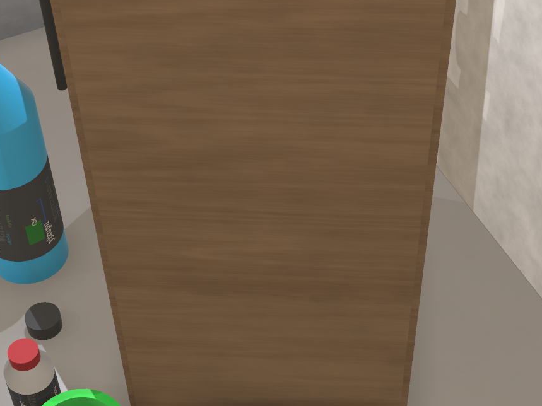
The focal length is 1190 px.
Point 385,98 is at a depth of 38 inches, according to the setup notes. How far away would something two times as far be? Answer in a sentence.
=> It works out to 76 inches.
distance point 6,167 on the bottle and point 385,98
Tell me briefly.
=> Straight line: 21 inches.
